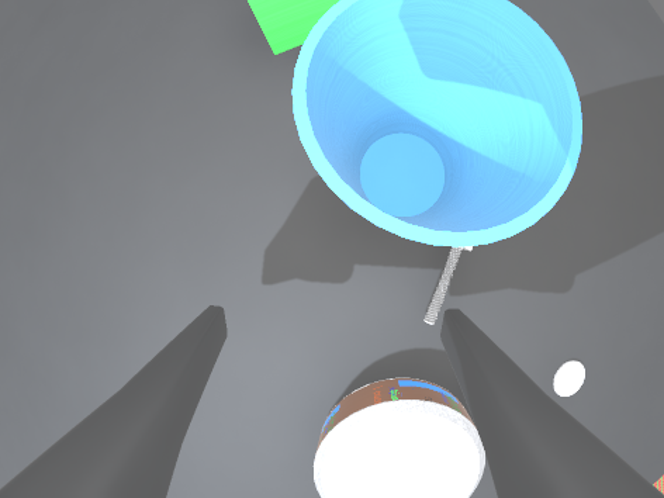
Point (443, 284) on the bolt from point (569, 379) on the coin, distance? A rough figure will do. ~10 centimeters
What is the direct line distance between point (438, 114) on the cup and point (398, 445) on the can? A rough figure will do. ~15 centimeters
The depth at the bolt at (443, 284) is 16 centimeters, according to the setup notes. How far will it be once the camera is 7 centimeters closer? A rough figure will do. 9 centimeters
